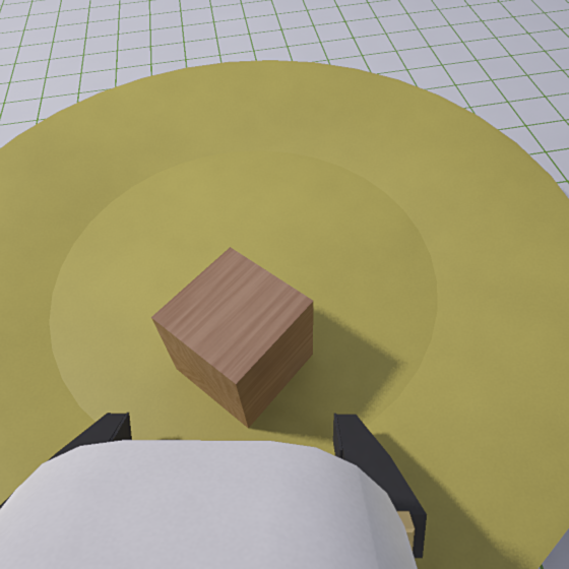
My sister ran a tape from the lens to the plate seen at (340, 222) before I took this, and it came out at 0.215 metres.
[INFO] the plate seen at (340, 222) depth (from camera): 0.215 metres.
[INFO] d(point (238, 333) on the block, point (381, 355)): 0.059 metres.
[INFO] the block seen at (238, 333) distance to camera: 0.144 metres.
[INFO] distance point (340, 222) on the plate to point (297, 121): 0.067 metres.
